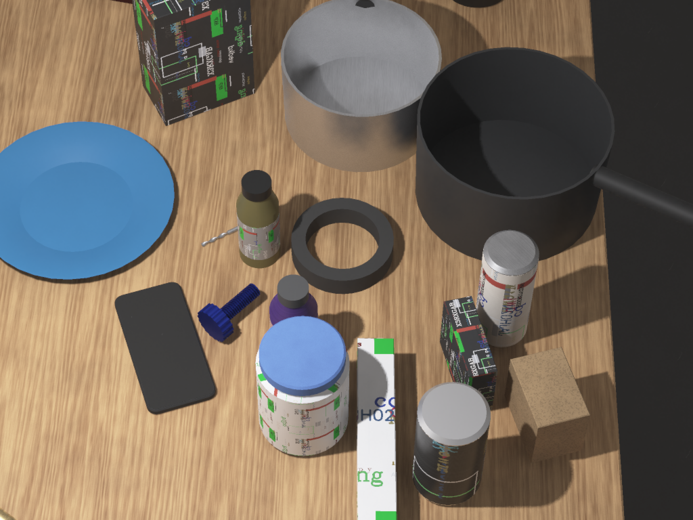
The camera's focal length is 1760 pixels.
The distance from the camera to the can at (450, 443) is 1.56 meters.
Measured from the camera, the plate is 1.86 meters away.
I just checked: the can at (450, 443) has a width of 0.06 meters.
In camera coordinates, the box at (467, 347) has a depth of 1.57 meters.
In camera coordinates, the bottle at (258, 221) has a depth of 1.64 meters.
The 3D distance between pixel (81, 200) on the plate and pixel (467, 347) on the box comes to 0.43 meters.
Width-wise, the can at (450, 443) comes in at 0.06 meters.
